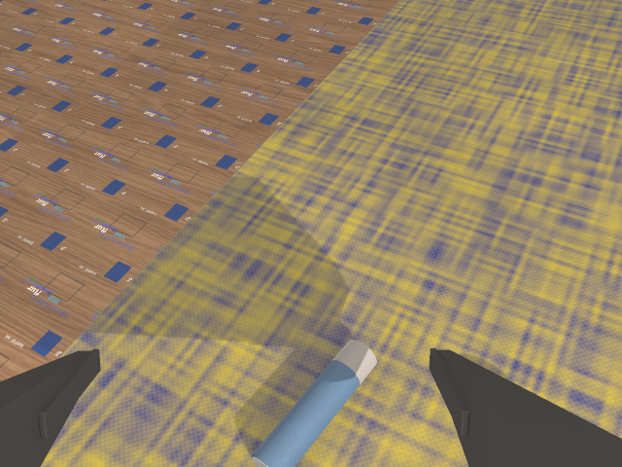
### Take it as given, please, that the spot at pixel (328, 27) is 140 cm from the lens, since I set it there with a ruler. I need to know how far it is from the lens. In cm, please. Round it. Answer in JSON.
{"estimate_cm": 140}

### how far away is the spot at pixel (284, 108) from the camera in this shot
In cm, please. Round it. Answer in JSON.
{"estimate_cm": 118}

